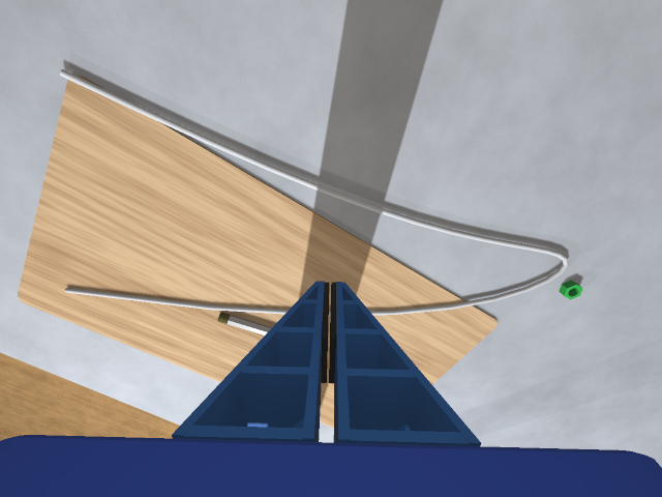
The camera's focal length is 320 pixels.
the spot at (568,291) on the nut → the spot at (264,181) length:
31.4 cm
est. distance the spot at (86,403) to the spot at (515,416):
182.4 cm
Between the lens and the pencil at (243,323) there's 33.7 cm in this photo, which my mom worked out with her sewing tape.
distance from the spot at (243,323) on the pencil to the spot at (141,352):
13.6 cm
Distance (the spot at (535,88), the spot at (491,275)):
16.9 cm
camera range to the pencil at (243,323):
33.7 cm
